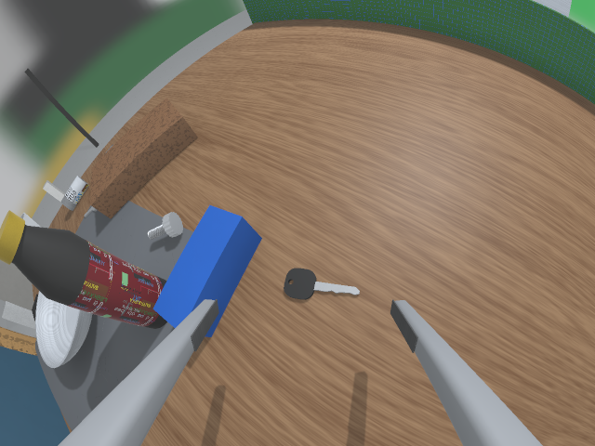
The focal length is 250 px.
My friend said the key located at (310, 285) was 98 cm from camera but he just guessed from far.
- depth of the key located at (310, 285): 17.3 cm
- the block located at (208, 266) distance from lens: 16.1 cm
